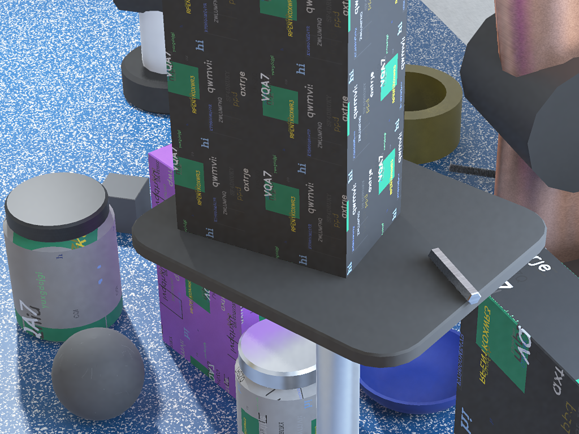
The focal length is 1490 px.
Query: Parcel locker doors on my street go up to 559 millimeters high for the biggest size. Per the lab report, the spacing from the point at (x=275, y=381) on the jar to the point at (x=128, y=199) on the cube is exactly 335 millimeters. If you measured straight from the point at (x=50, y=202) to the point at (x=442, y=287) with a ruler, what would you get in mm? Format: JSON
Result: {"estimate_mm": 482}
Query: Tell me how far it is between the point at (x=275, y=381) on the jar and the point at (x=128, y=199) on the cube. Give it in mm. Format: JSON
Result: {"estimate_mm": 335}
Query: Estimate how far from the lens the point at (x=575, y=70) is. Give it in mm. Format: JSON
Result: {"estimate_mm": 1022}
